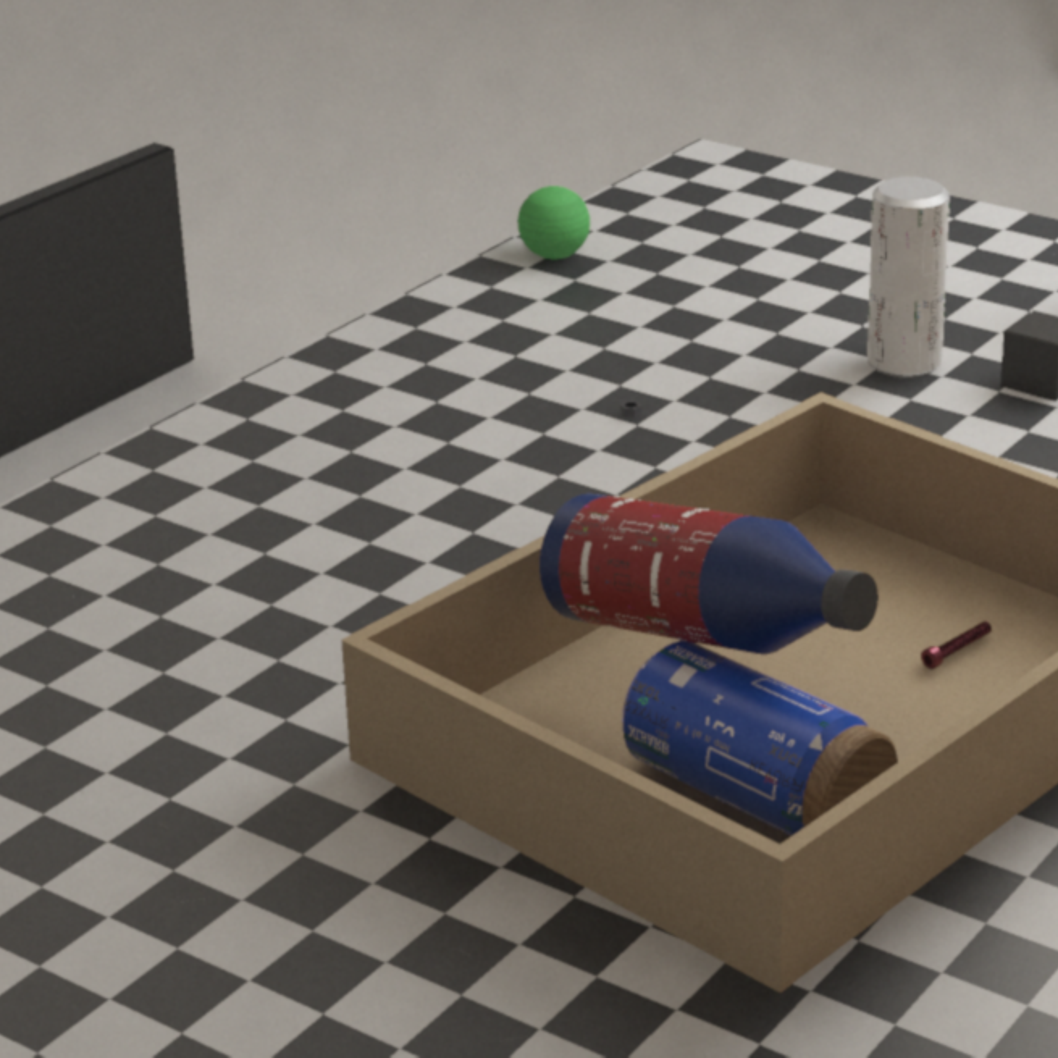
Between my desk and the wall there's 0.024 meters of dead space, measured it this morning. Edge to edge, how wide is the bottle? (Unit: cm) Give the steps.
Depth ≈ 134.0 cm
Edge pixels: (698, 642), (719, 513)
Apparent span = √((719 − 698)² + (642 − 513)²) = 131 px
Focal length ≈ 2590 px
True span = depth × apparent span / focal length = 134.0 × 131 / 2590 = 6.8 cm
